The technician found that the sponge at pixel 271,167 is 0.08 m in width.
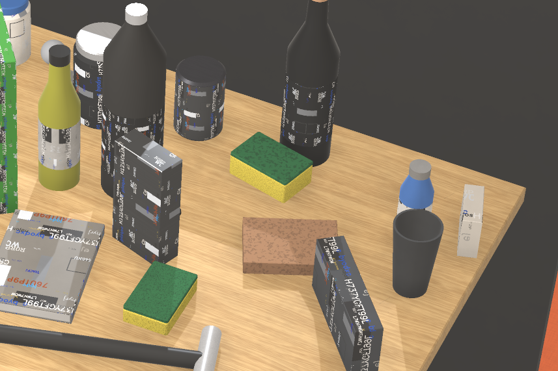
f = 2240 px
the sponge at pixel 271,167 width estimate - 0.08 m
